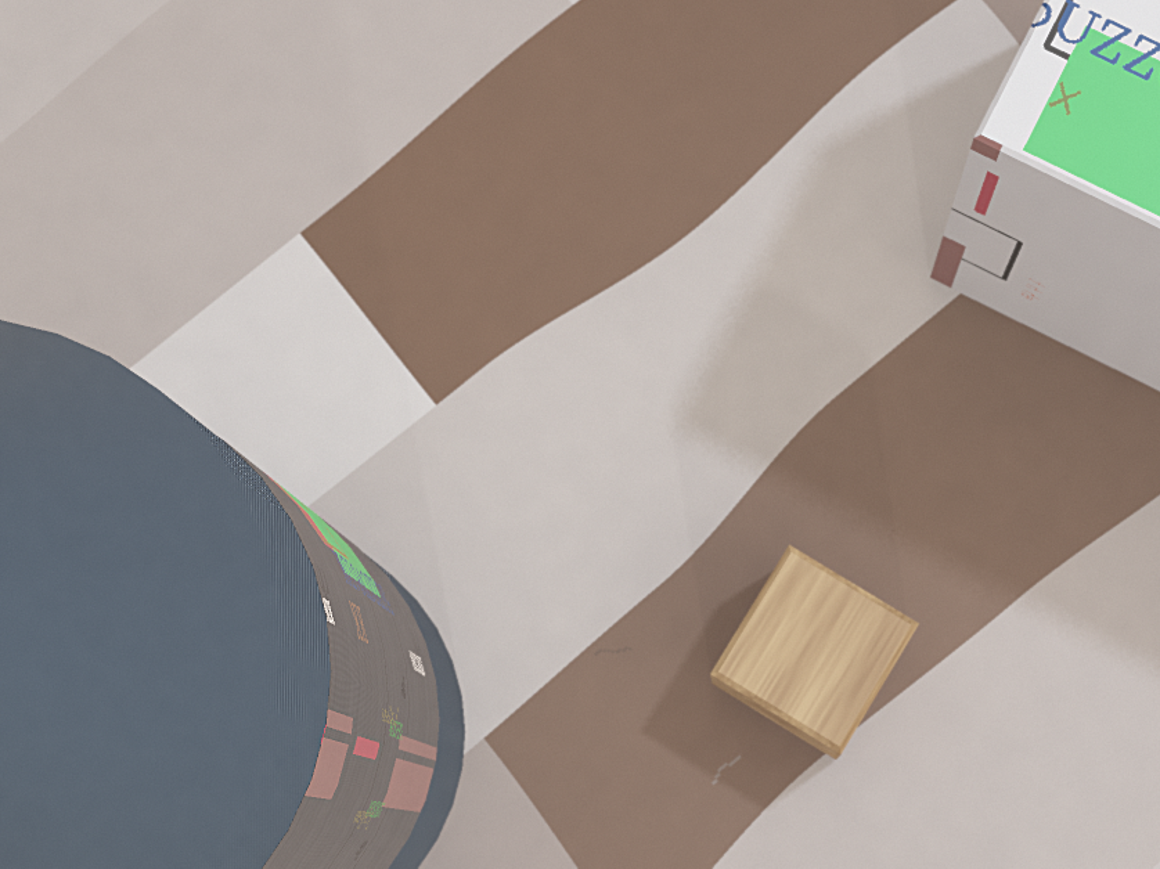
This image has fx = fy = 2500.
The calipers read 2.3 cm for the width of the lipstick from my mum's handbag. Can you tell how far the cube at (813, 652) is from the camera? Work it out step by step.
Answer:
True size ~ 2.6 cm
Opposite edges: (747, 612), (877, 691)
Size in the image = sqrt((877 - 747)**2 + (691 - 612)**2) = 152 px
Distance = focal length * true size / size in the image = 2500 * 2.6 / 152 = 42.8 cm
